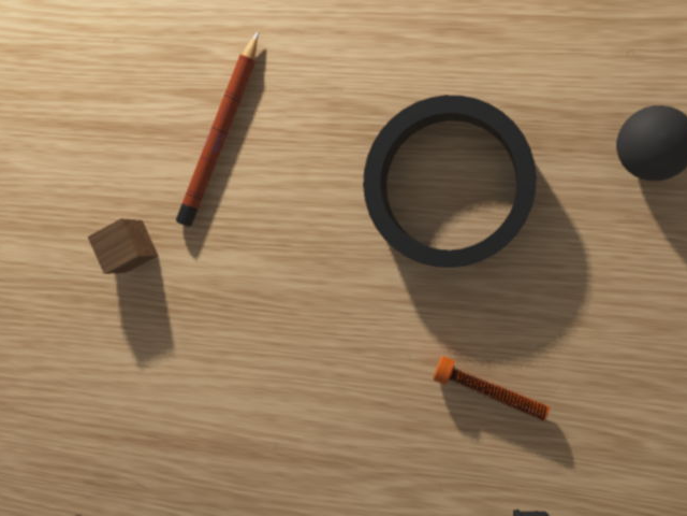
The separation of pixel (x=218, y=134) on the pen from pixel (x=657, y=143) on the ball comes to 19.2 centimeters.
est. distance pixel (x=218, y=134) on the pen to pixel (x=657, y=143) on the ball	19.2 centimeters.
